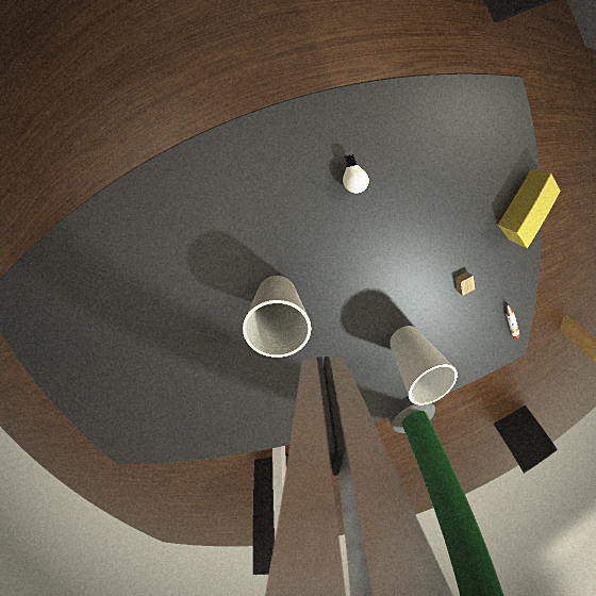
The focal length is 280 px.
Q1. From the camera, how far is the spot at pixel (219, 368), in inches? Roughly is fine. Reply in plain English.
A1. The spot at pixel (219, 368) sits 15 in from the camera.

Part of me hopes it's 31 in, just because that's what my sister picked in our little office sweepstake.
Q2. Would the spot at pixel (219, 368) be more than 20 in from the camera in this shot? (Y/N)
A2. N

